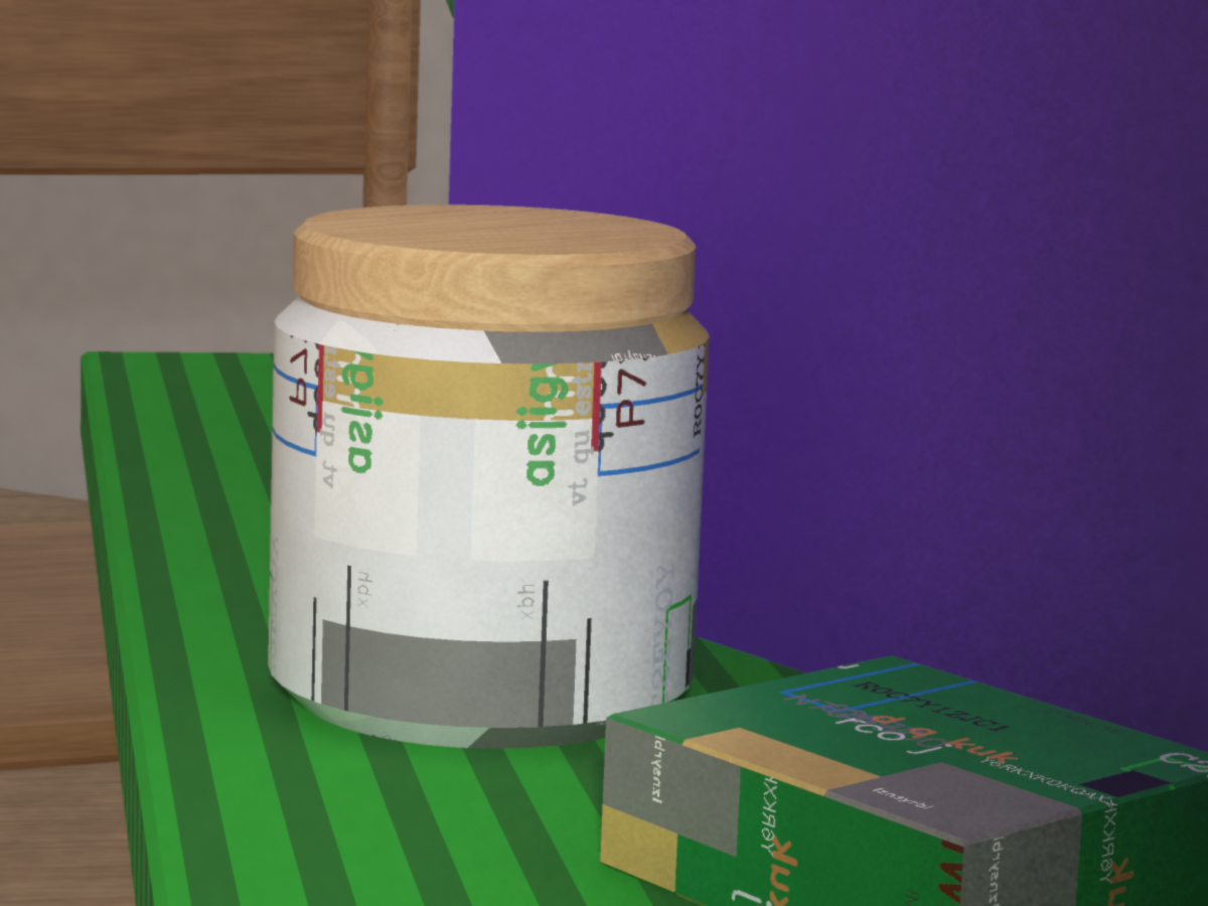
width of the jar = 3 in
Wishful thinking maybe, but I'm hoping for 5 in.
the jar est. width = 3 in
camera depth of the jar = 23 in
